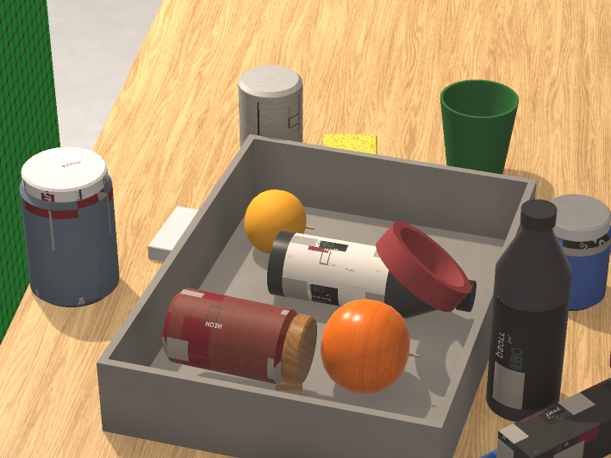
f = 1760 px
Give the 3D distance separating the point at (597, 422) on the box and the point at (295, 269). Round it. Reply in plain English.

Between the point at (597, 422) on the box and the point at (295, 269), the distance is 0.3 m.

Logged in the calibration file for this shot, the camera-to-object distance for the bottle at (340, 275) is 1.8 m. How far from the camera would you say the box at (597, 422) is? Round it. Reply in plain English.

The z-distance from the camera to the box at (597, 422) is 1.6 m.

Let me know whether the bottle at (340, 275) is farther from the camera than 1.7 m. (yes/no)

yes

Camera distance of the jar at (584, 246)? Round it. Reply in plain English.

The jar at (584, 246) is at a depth of 1.8 m.

